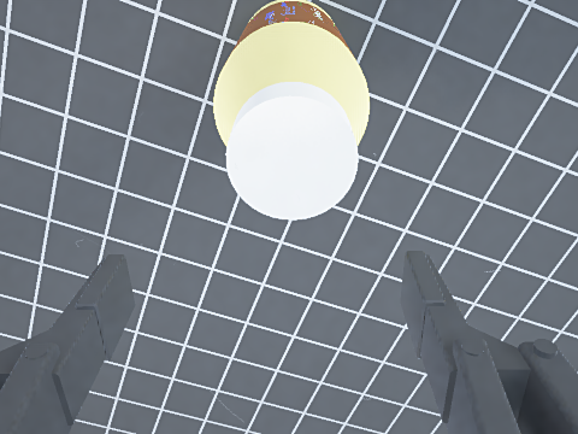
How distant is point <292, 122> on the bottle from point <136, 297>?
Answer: 22.1 cm.
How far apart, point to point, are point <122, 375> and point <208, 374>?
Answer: 5.7 cm.
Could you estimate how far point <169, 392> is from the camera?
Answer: 33.6 cm.
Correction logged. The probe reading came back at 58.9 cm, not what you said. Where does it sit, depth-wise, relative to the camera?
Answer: 58.9 cm.
